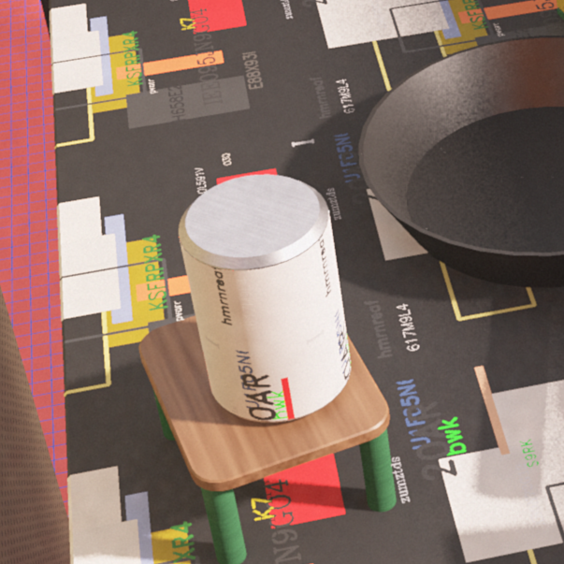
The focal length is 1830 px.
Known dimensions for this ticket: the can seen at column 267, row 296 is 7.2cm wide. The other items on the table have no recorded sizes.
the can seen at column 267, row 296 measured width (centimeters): 7.2
